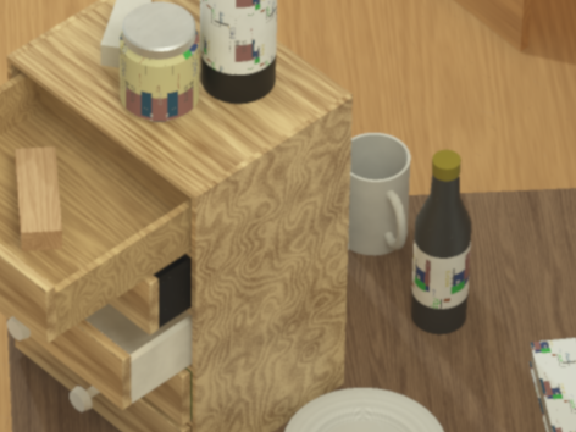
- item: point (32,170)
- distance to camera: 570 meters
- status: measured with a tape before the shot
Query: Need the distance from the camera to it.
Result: About 4.64 meters, going by the photo. Is 570 meters a typo?
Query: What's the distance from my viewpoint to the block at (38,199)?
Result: That's 4.61 meters.
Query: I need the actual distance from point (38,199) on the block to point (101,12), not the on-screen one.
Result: About 0.23 meters.
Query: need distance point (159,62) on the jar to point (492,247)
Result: Around 0.66 meters.
